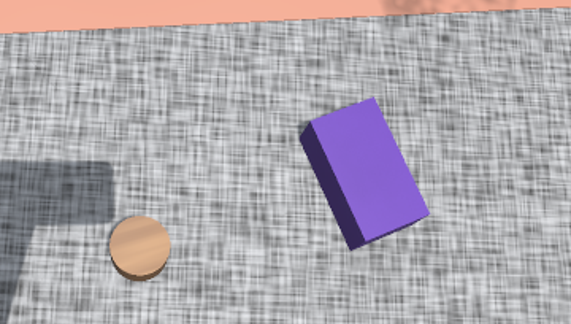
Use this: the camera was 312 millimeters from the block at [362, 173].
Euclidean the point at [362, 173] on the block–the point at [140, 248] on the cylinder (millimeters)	89
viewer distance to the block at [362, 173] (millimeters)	312
